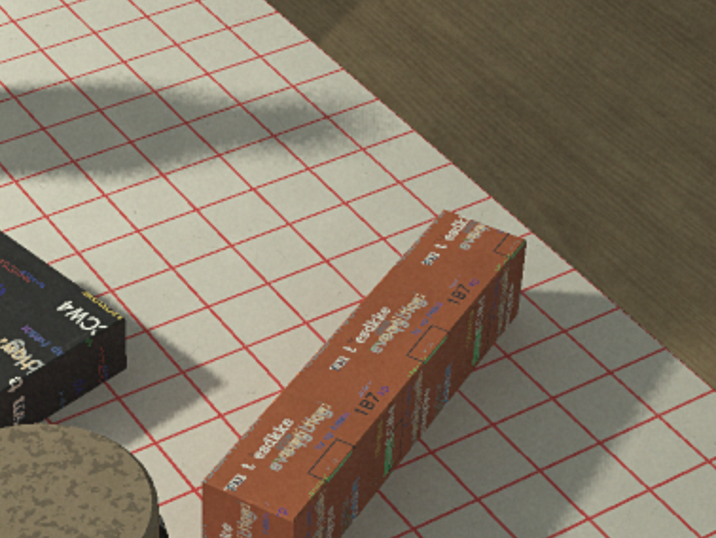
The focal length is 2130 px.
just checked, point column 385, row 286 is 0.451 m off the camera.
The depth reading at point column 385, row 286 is 0.451 m.
